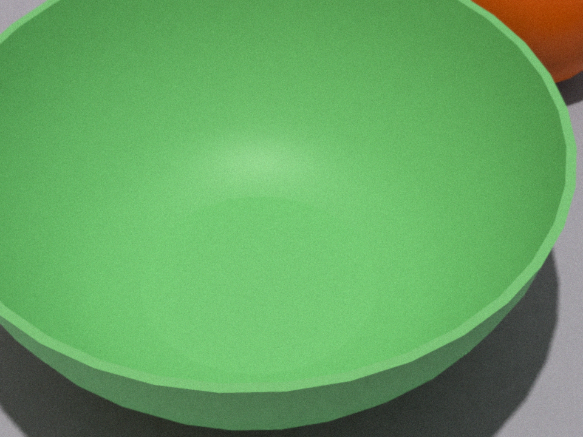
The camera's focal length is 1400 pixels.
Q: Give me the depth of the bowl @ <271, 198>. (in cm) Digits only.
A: 49.4
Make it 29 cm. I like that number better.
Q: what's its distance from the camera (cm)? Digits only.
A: 49.4
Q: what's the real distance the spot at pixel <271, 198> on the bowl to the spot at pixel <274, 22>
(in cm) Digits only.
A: 6.2
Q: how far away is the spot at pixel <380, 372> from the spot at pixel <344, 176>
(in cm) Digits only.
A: 14.7
